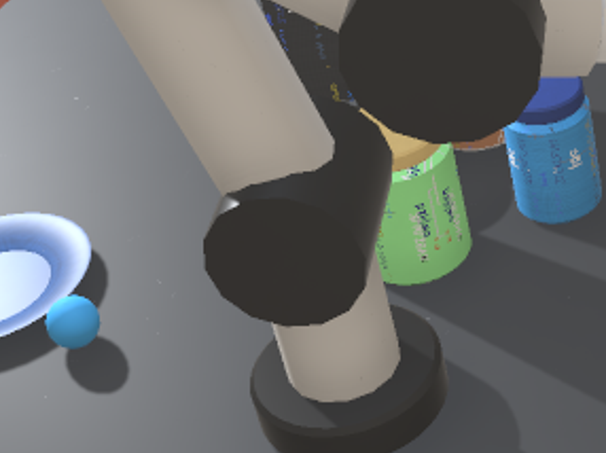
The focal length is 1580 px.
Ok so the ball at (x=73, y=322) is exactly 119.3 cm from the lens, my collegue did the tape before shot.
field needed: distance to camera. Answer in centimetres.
119.3
